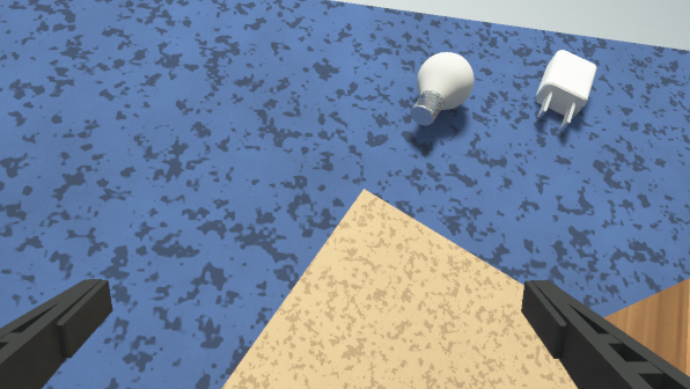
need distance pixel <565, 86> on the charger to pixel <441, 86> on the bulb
0.072 metres
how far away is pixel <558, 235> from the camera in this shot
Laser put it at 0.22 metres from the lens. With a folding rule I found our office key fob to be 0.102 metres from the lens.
0.22 metres
